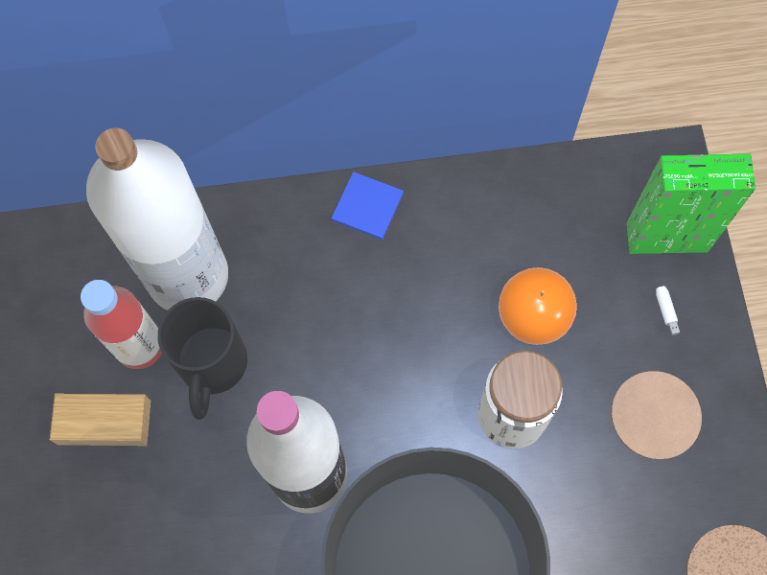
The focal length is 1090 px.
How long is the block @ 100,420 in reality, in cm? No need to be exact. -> 9 cm
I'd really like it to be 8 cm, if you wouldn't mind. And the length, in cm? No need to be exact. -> 9 cm
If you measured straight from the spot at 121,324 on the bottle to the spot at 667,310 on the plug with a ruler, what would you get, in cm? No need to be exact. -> 55 cm
